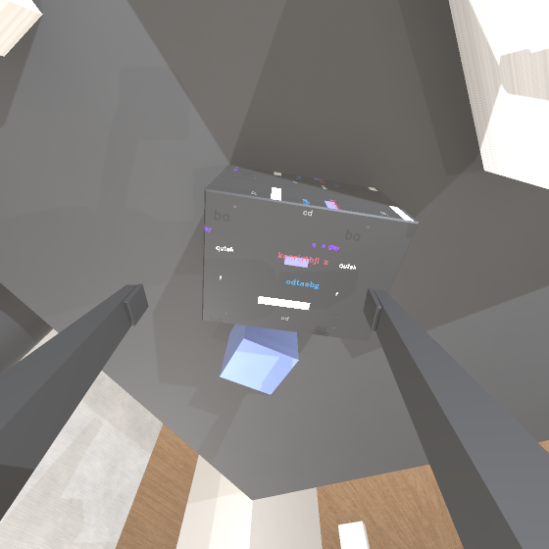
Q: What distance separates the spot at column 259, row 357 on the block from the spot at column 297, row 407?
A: approx. 14.2 centimeters
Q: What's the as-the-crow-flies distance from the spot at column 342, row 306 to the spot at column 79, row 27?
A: approx. 20.5 centimeters
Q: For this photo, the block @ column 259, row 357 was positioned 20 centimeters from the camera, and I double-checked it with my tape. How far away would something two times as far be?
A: 40 centimeters
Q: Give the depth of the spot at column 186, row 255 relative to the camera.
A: approx. 21.5 centimeters
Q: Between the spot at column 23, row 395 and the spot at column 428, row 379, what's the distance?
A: approx. 11.1 centimeters
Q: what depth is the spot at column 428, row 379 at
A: approx. 8 centimeters
